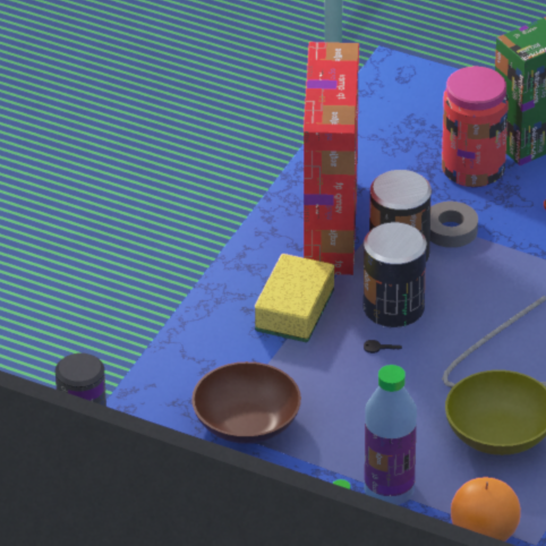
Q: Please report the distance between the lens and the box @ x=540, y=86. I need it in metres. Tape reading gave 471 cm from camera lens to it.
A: That's 4.71 m.
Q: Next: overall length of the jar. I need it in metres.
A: 0.16 m.
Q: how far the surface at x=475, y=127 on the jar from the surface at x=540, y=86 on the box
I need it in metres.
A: I get 0.11 m.
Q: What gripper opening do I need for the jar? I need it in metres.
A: 0.08 m
